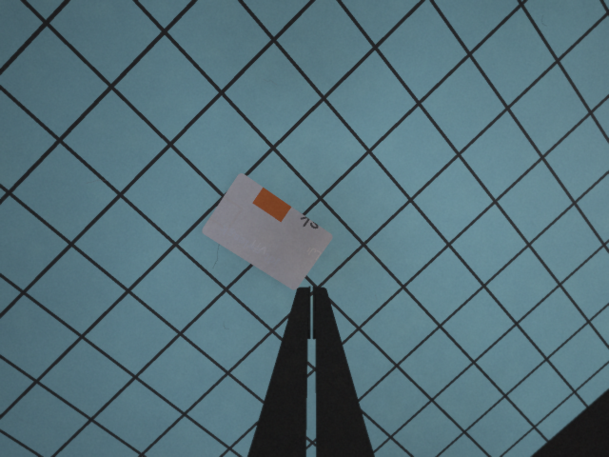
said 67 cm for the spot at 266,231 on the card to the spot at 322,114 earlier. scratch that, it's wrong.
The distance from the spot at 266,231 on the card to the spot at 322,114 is 9.5 cm.
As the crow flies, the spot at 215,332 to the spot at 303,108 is 18.5 cm.
